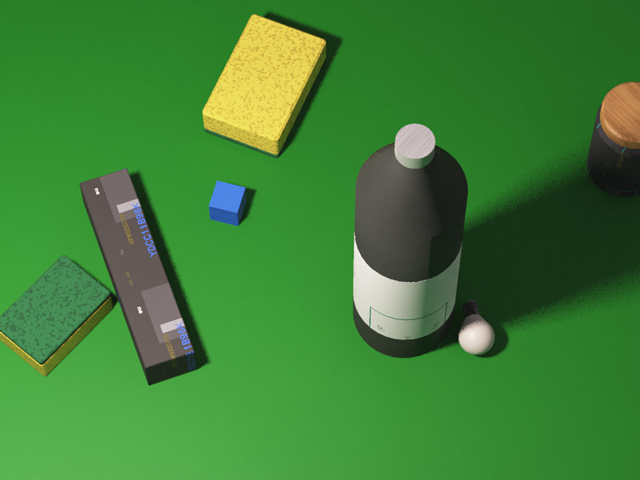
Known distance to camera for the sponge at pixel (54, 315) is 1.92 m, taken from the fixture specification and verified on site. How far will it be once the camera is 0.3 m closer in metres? 1.62 m
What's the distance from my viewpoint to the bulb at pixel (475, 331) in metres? 1.91 m
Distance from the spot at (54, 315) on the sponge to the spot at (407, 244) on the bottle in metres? 0.35 m
